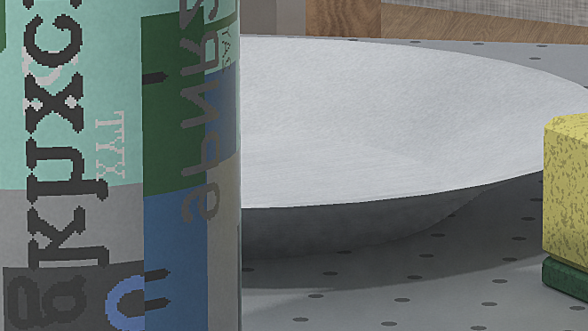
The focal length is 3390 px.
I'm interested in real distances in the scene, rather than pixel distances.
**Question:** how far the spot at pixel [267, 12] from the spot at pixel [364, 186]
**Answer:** 2.627 m

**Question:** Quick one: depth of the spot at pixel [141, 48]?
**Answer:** 0.554 m

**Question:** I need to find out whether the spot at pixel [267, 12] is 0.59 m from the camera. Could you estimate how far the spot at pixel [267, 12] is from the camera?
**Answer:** 3.392 m

